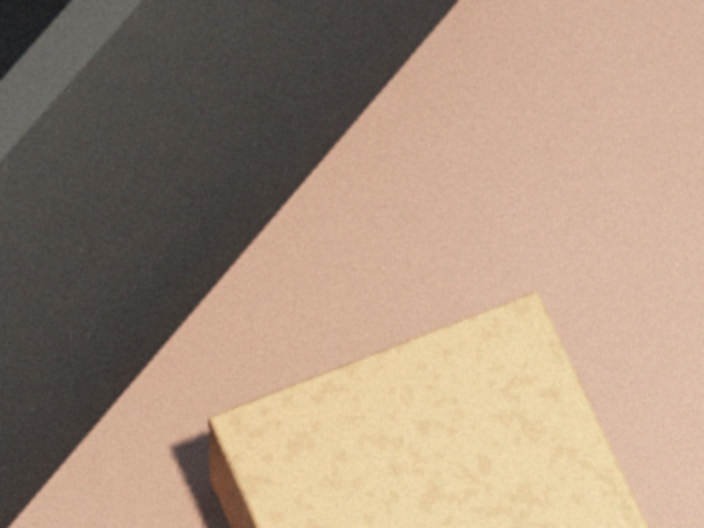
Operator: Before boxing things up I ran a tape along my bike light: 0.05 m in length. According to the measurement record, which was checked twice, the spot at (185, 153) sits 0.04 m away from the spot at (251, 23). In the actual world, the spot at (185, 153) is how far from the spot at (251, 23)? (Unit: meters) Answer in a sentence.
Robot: The straight-line distance between the spot at (185, 153) and the spot at (251, 23) is 0.04 m.
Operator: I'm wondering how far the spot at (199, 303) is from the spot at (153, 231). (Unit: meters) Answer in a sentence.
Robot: The straight-line distance between the spot at (153, 231) and the spot at (199, 303) is 0.08 m.
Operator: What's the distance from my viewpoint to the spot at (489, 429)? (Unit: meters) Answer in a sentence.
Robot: The spot at (489, 429) sits 1.32 m from the camera.
